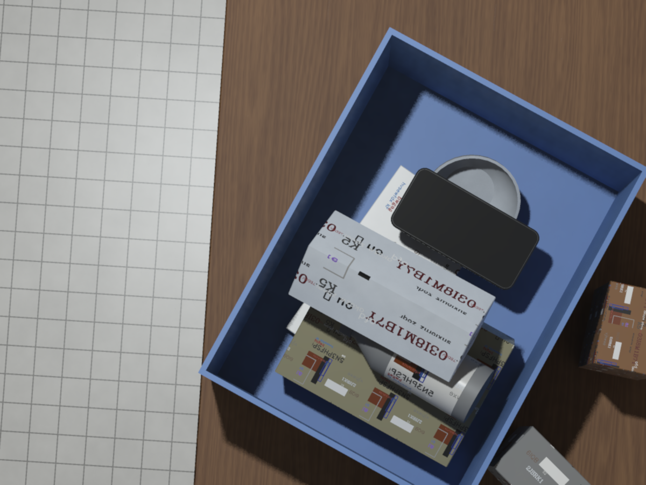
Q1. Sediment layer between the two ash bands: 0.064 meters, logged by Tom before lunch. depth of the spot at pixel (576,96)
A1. Around 2.71 meters

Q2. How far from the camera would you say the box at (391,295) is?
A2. Around 2.47 meters

